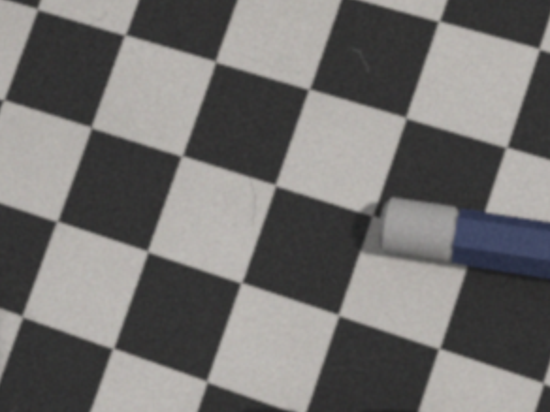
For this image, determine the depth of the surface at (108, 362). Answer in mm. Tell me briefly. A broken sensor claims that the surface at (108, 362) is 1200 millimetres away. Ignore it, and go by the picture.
It's 179 millimetres away.
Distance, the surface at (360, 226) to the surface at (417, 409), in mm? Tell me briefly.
33 millimetres
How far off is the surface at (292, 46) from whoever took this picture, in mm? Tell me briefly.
Its depth is about 183 millimetres.
